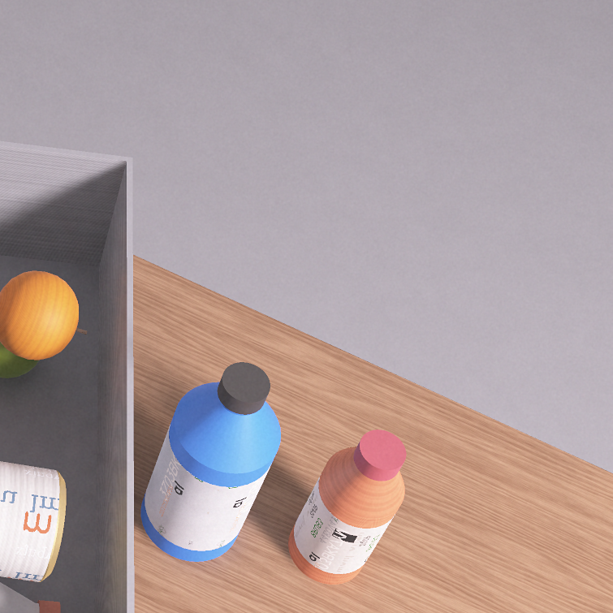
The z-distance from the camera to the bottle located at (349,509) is 98.8 cm.
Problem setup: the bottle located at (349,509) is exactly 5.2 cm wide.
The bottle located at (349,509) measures 5.2 cm across.
